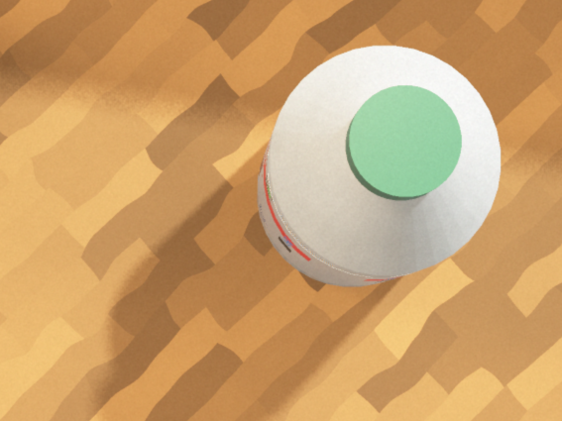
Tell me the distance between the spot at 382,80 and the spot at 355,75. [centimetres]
About 1cm.
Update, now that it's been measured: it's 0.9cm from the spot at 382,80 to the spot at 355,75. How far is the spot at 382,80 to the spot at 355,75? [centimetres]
I get 0.9cm.
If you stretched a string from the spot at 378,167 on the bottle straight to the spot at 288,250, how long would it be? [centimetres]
It comes to 11.1cm.
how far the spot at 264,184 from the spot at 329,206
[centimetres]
I get 6cm.
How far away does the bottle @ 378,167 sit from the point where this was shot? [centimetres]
Depth: 43cm.
